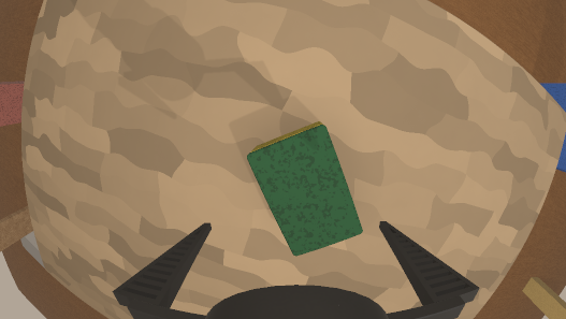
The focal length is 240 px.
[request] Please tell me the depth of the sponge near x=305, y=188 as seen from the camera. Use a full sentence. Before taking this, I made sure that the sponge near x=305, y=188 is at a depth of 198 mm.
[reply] Relative to the camera, the sponge near x=305, y=188 sits at a depth of 198 mm.
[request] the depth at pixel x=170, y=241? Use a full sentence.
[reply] The camera sees pixel x=170, y=241 at a depth of 270 mm.
